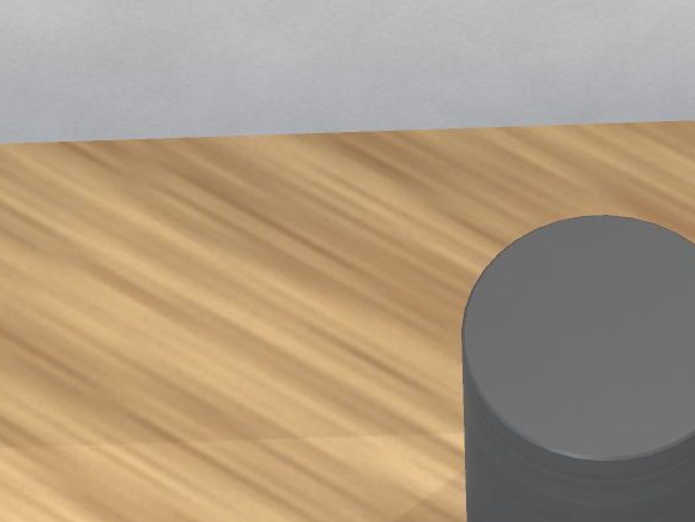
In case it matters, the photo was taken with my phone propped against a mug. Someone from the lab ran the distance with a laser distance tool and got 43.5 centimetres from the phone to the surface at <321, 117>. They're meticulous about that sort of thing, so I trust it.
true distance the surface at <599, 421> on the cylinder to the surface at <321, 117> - 10 centimetres
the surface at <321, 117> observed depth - 43.5 centimetres
